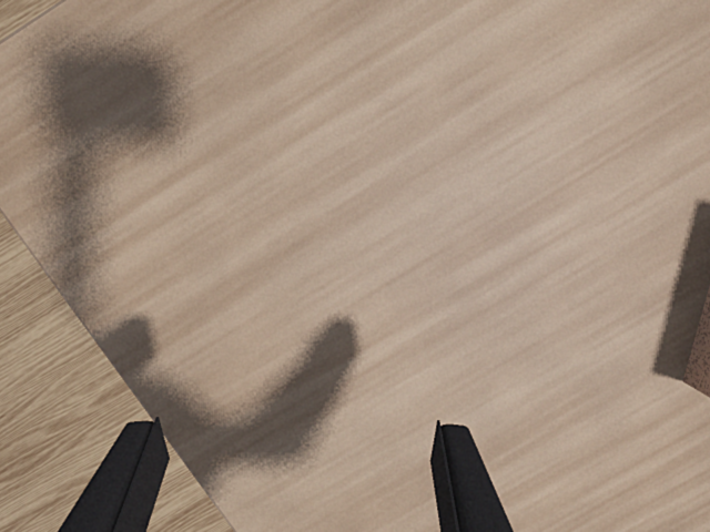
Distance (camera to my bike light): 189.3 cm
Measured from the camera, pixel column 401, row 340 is 20.9 cm away.
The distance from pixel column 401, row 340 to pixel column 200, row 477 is 9.9 cm.
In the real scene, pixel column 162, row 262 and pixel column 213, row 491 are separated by 9.6 cm, point to point.
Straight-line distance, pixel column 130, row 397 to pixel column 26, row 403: 19.6 cm.
